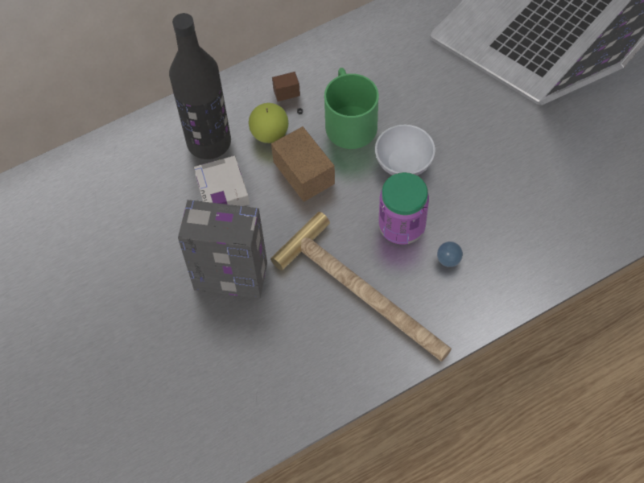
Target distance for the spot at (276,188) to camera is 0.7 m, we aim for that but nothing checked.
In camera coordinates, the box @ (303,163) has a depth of 1.63 m.
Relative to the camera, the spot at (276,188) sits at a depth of 1.67 m.
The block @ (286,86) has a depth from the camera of 1.73 m.
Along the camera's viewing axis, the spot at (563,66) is 1.76 m out.
